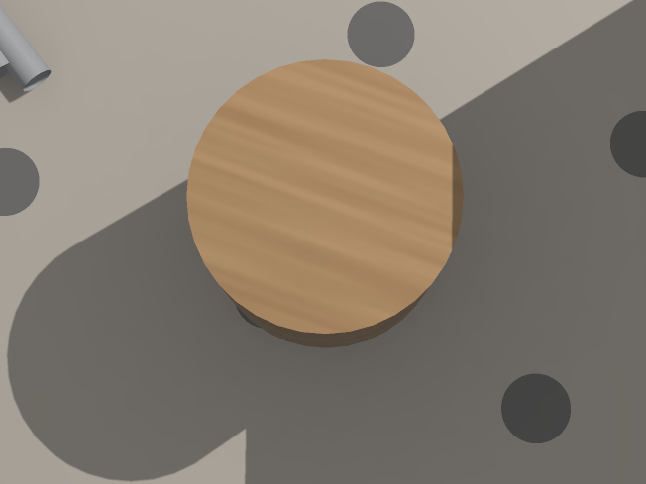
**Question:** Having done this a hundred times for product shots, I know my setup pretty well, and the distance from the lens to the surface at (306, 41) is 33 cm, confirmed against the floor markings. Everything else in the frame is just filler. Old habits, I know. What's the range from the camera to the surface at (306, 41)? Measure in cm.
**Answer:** 33

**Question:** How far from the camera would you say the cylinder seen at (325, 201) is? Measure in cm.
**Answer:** 27.4

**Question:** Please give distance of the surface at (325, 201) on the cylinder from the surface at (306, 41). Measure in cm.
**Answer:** 6.6

